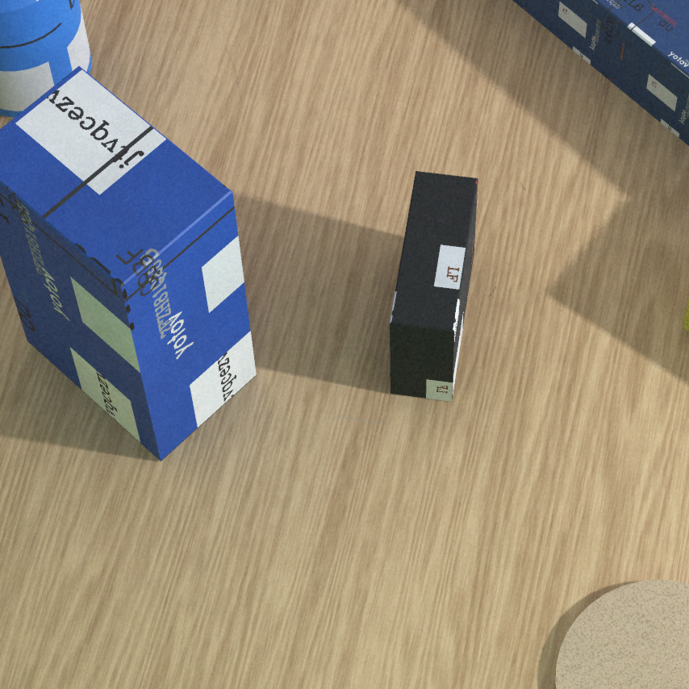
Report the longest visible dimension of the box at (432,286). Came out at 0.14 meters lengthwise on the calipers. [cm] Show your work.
Actual size = 14.0 cm, as given
No estimate is needed, so the answer is 14.0 cm.
